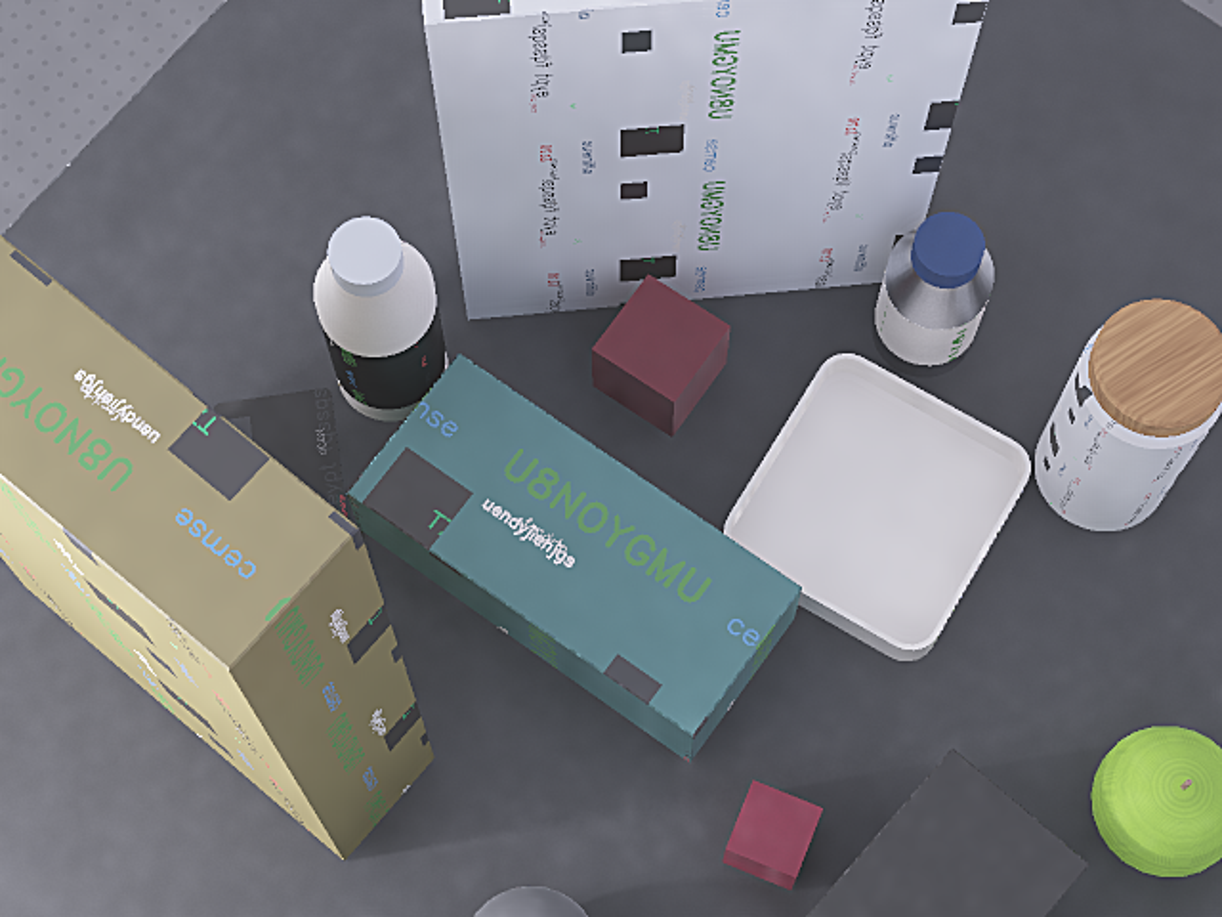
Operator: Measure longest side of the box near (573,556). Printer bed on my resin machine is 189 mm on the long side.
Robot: Probably 185 mm.
